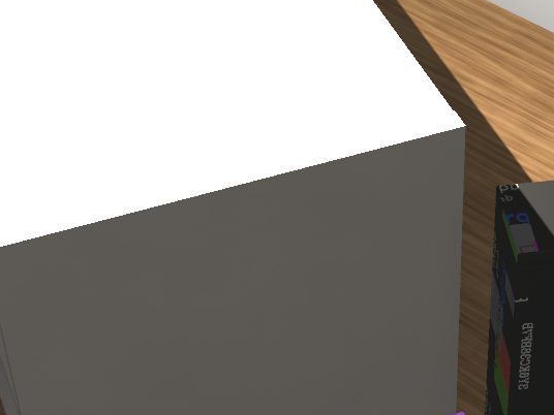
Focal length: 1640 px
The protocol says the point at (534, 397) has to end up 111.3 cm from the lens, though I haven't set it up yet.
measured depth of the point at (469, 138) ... 124.3 cm.
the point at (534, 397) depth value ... 90.6 cm.
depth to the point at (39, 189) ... 78.2 cm.
